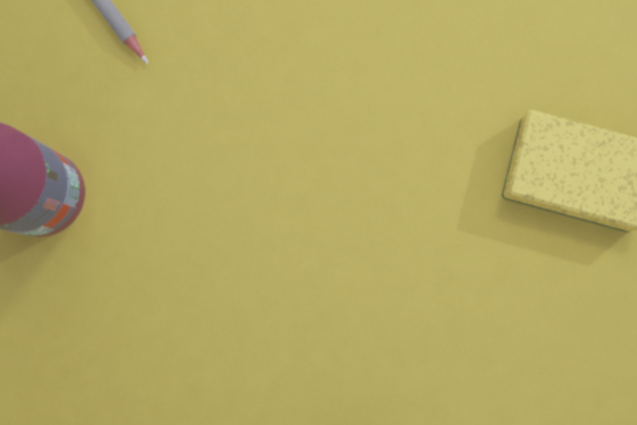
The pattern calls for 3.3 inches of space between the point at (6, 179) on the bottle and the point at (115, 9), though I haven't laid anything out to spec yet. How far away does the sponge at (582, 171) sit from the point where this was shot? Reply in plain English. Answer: Approximately 22.7 inches.
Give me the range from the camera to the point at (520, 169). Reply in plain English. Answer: I'd estimate 22.7 inches.
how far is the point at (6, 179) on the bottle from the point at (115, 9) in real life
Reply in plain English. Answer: 6.9 inches or so.
